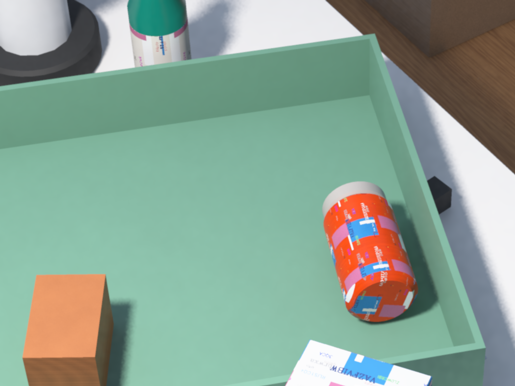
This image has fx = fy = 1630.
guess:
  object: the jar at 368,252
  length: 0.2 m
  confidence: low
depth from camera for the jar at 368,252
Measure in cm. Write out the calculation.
Actual size ≈ 12.9 cm
Endpoints: (345, 184), (389, 319)
Size in pixels = √((389 − 345)² + (319 − 184)²) = 142 px
Distance from the camera = focal length × actual size / size in pixels = 1630 × 12.9 / 142 = 148.1 cm
